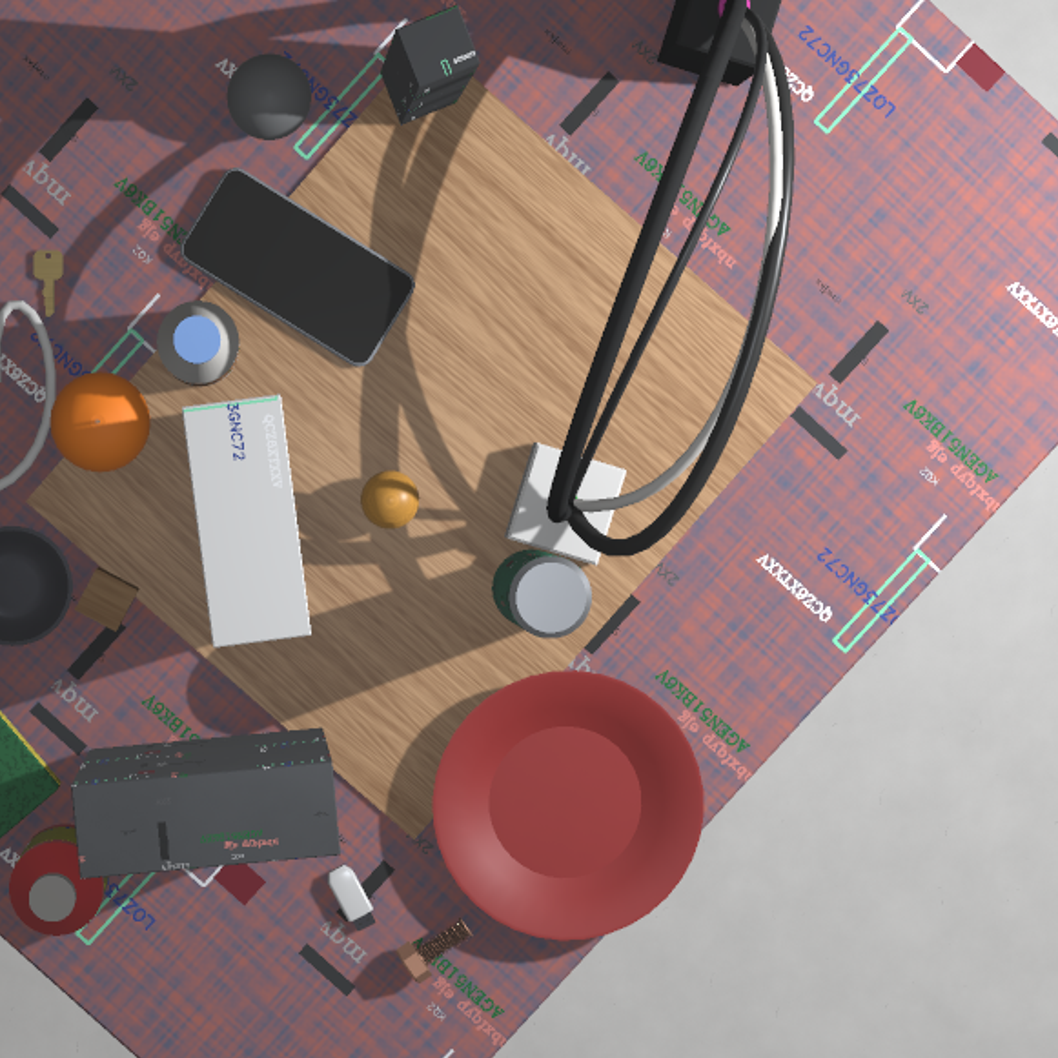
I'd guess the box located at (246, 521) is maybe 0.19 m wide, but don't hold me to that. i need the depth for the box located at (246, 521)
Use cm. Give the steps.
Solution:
True size ≈ 6.1 cm
Edge pixels: (197, 527), (296, 514)
Apparent size = sqrt((296 - 197)^2 + (527 - 514)^2) = 100 px
Focal length ≈ 2840 px
Depth = focal length * true size / apparent size = 2840 * 6.1 / 100 = 173.2 cm
